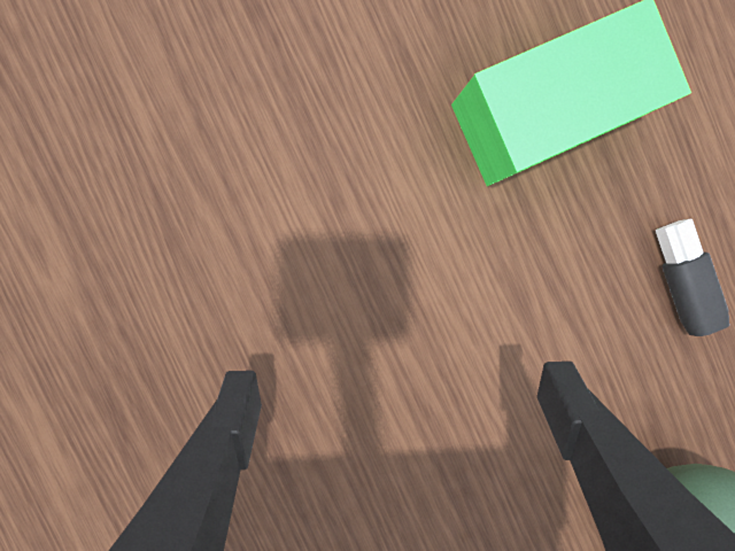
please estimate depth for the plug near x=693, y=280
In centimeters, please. 19.7
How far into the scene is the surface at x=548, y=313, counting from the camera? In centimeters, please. 20.6
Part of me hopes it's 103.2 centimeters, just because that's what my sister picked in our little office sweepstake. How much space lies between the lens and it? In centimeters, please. 20.6
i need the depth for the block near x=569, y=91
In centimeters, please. 17.1
